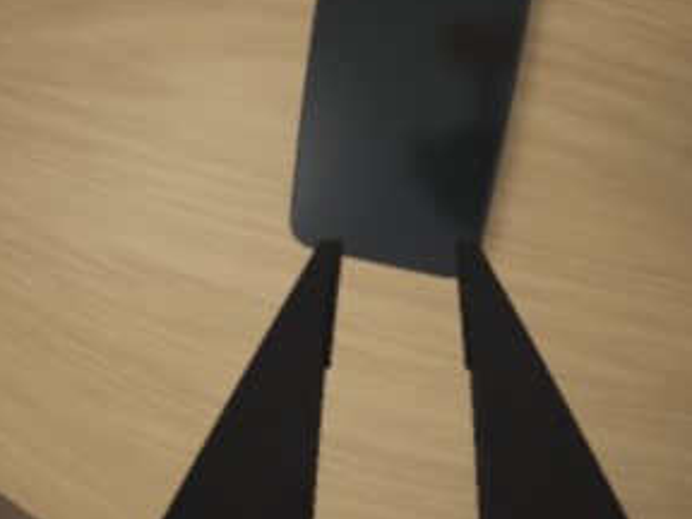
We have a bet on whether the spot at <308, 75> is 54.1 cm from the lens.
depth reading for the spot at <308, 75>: 17.1 cm
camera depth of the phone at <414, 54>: 15.9 cm
